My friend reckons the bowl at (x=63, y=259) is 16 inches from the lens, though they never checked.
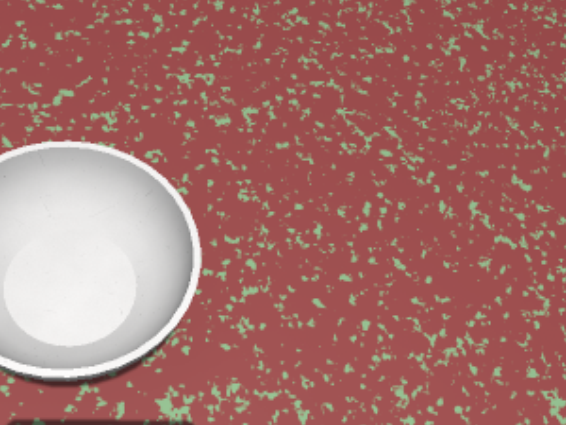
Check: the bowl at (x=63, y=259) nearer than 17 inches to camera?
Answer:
yes
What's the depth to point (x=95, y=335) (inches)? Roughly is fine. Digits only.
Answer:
12
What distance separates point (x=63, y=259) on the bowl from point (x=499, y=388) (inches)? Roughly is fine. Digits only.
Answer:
8
